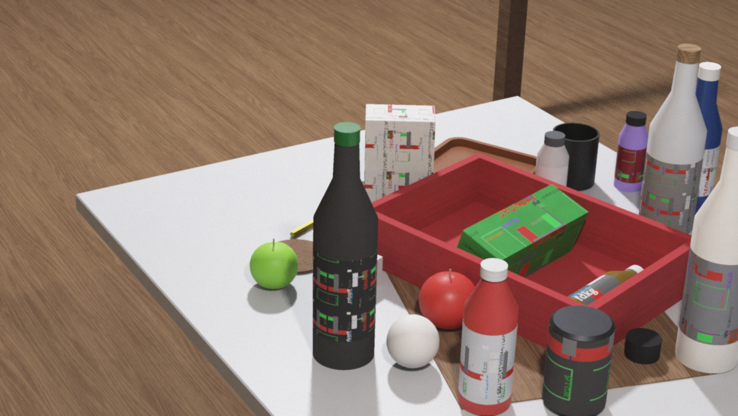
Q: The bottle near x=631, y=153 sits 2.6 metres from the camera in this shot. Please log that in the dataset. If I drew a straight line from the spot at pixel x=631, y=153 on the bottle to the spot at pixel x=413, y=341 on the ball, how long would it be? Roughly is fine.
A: roughly 0.8 metres
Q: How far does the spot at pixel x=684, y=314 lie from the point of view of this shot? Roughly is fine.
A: roughly 2.1 metres
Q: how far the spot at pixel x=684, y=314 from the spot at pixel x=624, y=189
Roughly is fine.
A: roughly 0.6 metres
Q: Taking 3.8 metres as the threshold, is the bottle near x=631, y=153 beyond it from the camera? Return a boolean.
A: false
